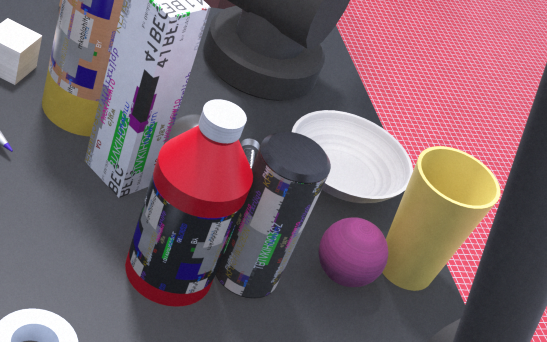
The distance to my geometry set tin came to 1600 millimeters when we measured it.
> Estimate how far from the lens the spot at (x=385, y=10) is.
2874 millimeters.
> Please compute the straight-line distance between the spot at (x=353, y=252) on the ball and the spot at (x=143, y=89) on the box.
207 millimeters.
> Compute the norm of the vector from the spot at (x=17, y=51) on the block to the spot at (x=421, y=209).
371 millimeters.
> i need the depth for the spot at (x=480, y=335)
514 millimeters.
